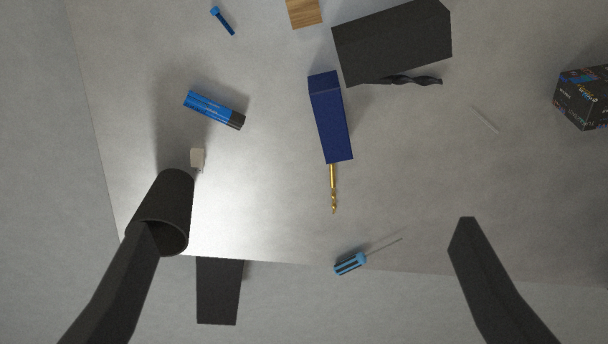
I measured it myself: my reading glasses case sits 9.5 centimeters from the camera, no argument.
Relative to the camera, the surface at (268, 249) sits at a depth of 57.4 centimeters.
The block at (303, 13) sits 32.2 centimeters from the camera.
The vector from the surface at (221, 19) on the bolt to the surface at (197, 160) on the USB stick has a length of 17.1 centimeters.
